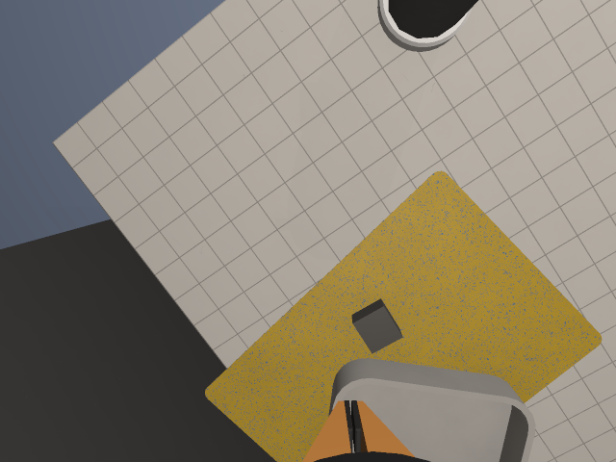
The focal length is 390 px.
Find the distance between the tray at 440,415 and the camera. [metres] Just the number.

0.474

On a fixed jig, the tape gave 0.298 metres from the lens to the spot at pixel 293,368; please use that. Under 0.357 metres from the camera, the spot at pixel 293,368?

Yes

